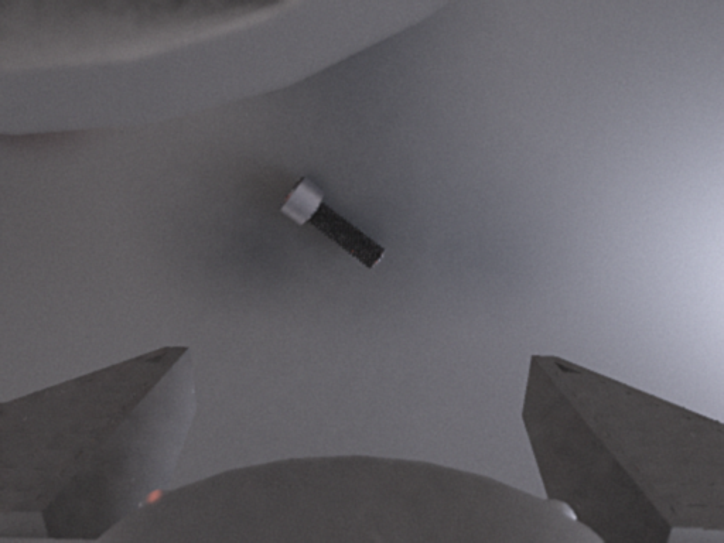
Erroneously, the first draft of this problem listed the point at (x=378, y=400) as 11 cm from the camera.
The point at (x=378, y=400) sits 13.8 cm from the camera.
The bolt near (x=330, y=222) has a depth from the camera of 11.4 cm.
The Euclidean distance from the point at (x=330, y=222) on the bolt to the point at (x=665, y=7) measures 7.8 cm.
